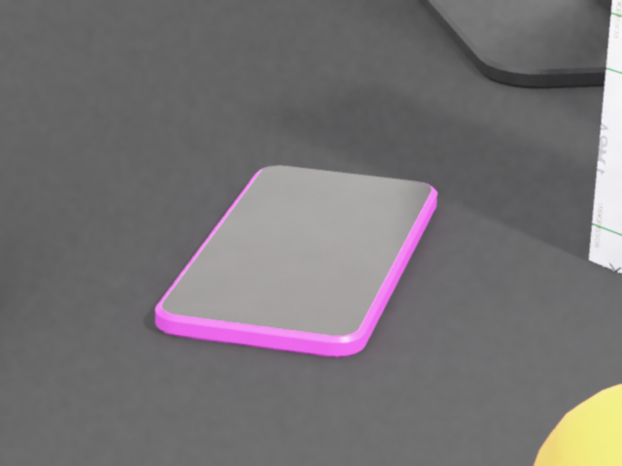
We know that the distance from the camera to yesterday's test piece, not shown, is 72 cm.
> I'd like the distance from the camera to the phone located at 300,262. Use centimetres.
80.8 cm
